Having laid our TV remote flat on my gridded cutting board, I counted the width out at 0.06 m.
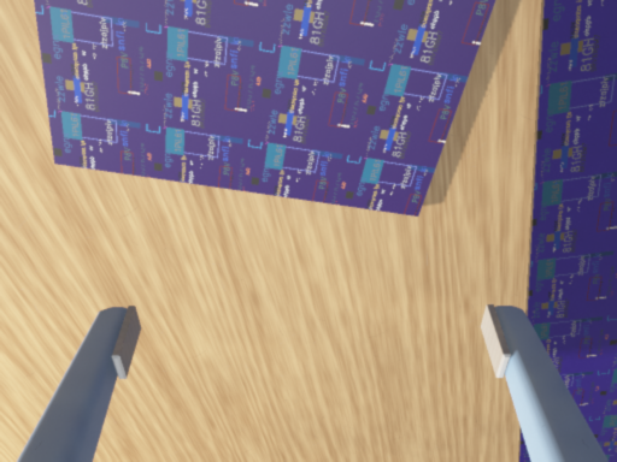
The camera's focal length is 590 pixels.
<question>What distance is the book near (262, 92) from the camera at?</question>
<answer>0.333 m</answer>
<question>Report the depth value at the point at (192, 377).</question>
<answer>0.517 m</answer>
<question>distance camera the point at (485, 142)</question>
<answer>0.364 m</answer>
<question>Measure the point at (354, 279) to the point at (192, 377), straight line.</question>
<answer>0.183 m</answer>
